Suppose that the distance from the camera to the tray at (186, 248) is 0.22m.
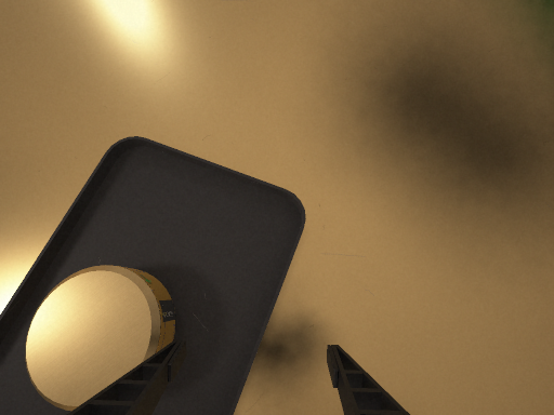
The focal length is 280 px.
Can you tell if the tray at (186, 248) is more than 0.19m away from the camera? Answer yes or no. Yes
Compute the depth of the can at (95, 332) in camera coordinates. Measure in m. About 0.17m
